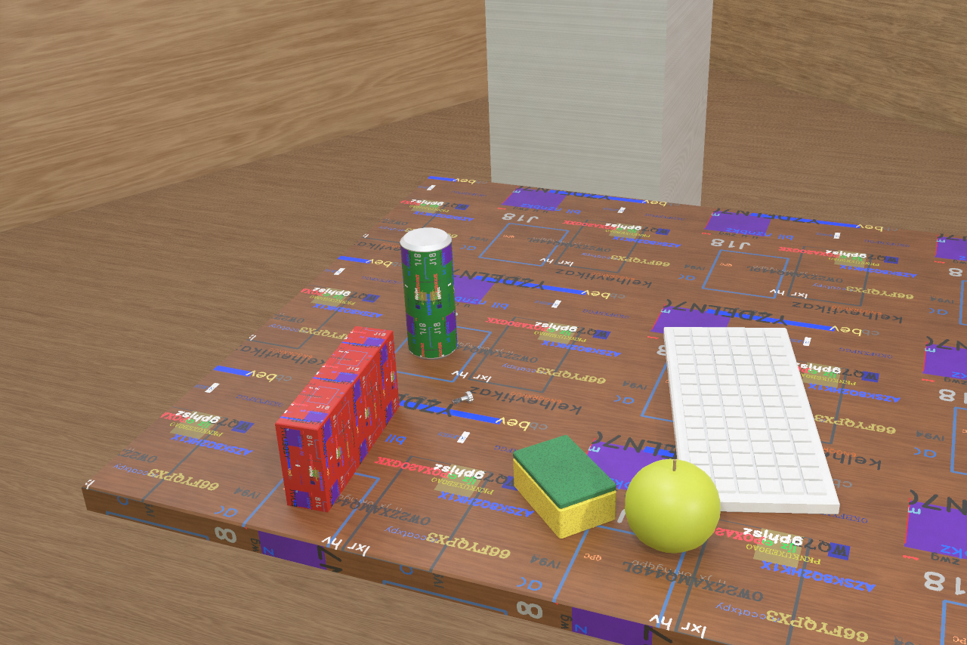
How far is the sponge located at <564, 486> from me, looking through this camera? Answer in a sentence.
The camera is 95 cm from the sponge located at <564, 486>.
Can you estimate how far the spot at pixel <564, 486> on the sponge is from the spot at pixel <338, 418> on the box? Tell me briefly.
Somewhere around 20 cm.
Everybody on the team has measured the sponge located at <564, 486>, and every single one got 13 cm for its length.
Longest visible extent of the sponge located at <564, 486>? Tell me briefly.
13 cm, as you mentioned.
